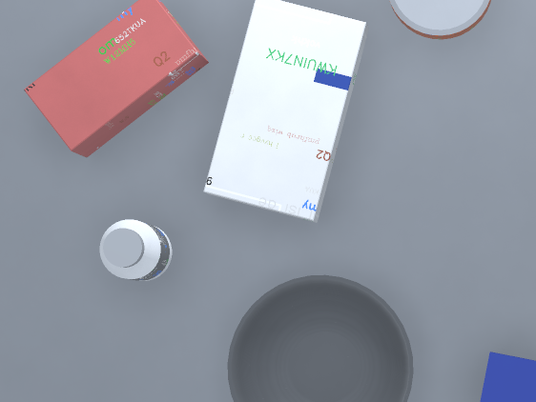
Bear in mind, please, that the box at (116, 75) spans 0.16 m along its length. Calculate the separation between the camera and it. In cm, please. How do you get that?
Physical size = 16.0 cm (given)
Opposite edges: (51, 126), (180, 26)
Size in the image = sqrt((180 - 51)**2 + (126 - 26)**2) = 163 px
Focal length ~ 2510 px
Distance from the camera = focal length * physical size / size in the image = 2510 * 16.0 / 163 = 246.4 cm
